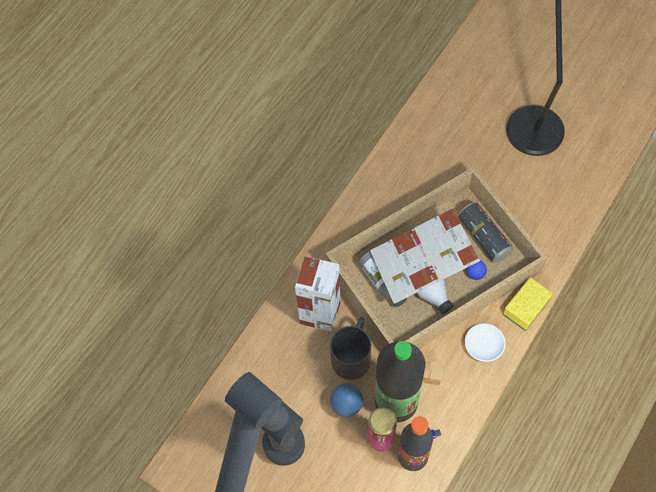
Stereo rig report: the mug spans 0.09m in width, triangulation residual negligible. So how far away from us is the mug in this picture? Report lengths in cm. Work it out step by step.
Real span ≈ 9.0 cm (given)
Opposite edges: (330, 350), (371, 347)
Span in pixels = √((371 - 330)² + (350 - 347)²) = 41 px
Focal length ≈ 1000 px
Distance from the camera = focal length × real span / span in pixels = 1000 × 9.0 / 41 = 219.5 cm
